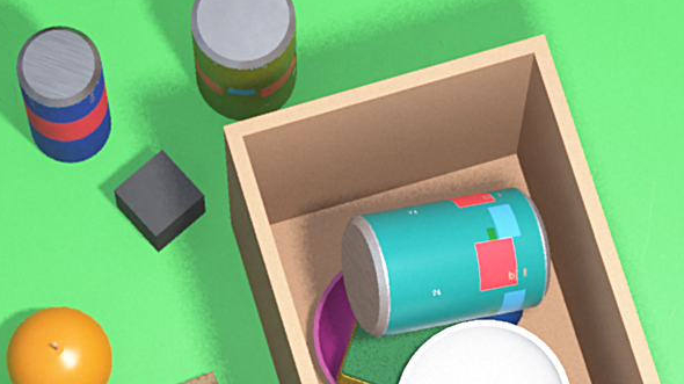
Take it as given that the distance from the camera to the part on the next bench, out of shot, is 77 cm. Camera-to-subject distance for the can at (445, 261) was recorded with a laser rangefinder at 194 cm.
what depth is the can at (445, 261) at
194 cm
